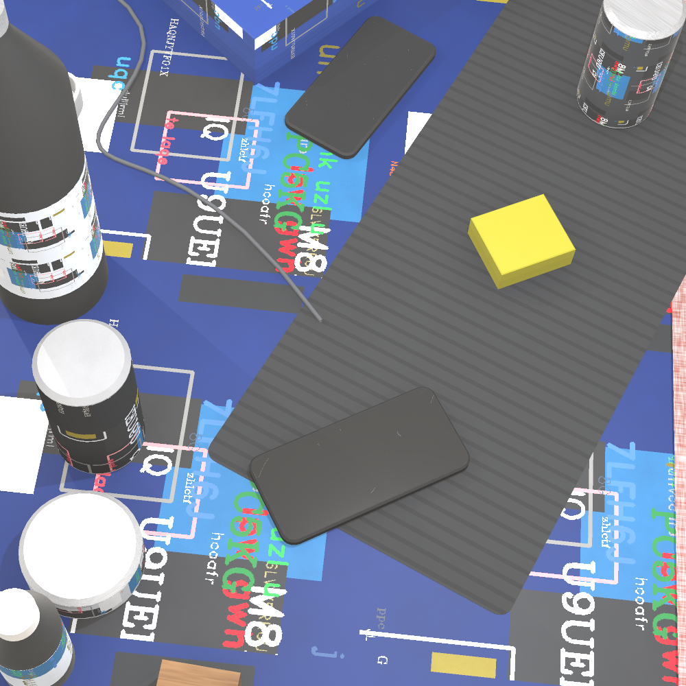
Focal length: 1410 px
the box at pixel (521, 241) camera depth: 111.6 cm
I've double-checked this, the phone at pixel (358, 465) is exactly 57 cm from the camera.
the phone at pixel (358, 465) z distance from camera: 57 cm
